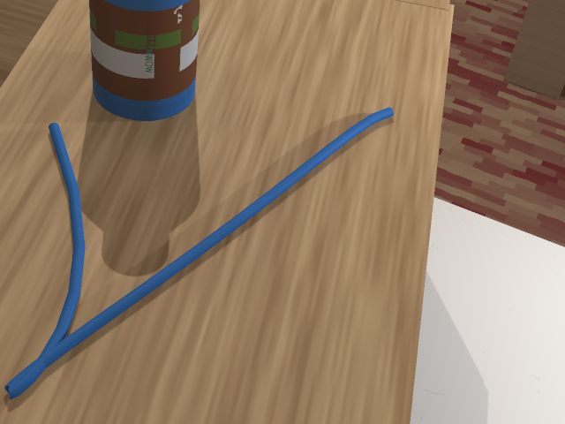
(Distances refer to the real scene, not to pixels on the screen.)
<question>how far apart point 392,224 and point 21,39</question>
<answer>About 41.2 cm.</answer>
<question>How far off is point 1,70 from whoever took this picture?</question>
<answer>It's 82.4 cm away.</answer>
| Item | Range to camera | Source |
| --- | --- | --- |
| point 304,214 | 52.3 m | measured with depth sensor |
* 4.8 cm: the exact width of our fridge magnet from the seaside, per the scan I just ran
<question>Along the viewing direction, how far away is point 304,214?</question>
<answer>I think there's been a mix-up: it looks like 52.3 cm, not 52.3 m.</answer>
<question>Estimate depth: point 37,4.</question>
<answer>Estimated at 76.5 cm.</answer>
